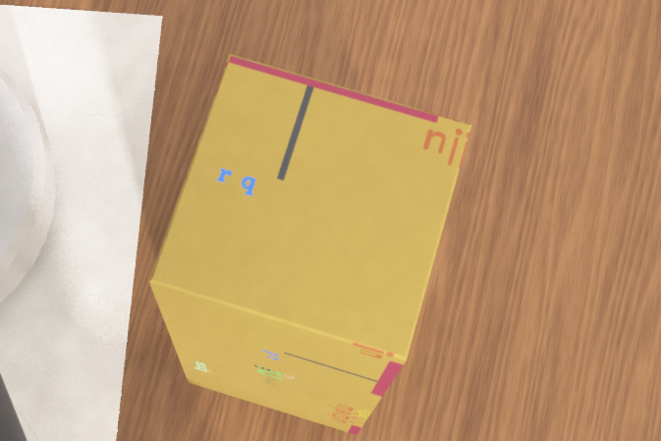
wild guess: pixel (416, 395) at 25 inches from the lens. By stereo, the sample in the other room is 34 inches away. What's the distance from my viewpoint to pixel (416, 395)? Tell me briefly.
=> About 20.6 inches.
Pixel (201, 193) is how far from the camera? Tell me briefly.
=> Around 13.6 inches.
